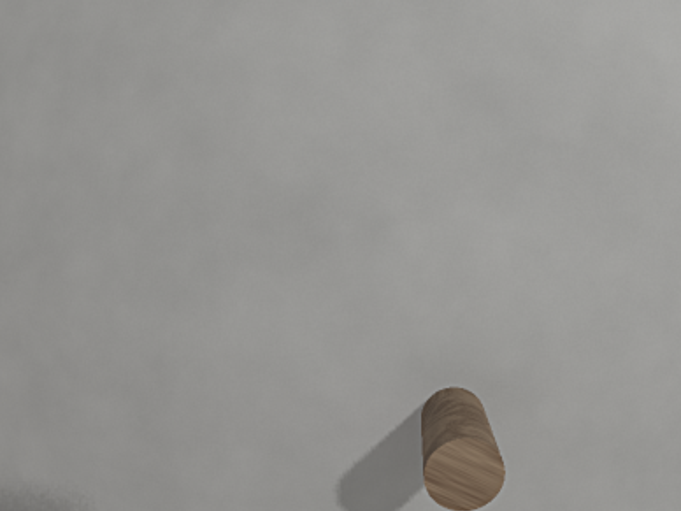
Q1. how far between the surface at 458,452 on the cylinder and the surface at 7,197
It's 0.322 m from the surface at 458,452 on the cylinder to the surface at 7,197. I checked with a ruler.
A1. 0.322 m

